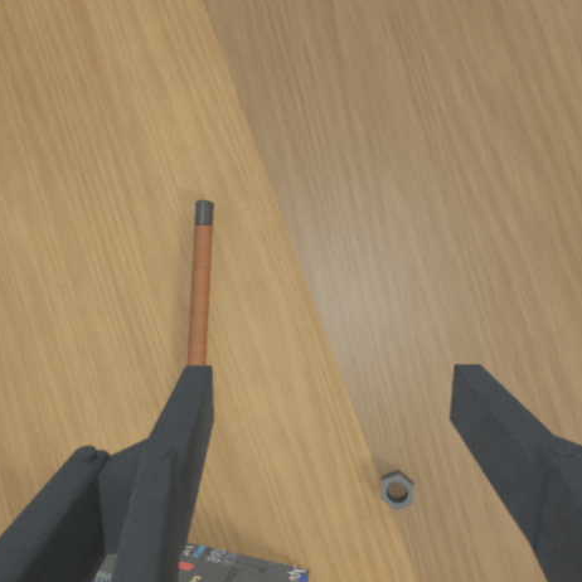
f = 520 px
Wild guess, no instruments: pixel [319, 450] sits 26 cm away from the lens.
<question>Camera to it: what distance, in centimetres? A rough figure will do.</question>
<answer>Estimated at 28 cm.</answer>
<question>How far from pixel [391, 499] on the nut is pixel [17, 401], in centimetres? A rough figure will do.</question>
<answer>It comes to 23 cm.</answer>
